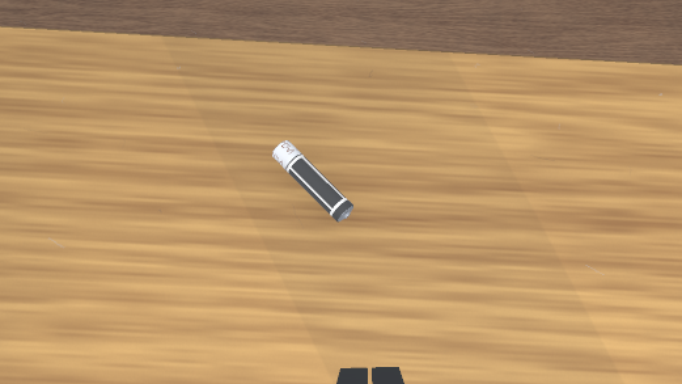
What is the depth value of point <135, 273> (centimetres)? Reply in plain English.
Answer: It's roughly 26.1 centimetres from the lens.
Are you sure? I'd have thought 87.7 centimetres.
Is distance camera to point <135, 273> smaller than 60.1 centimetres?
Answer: Yes.
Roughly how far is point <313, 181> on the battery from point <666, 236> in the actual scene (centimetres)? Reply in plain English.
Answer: About 16.4 centimetres, straight-line.
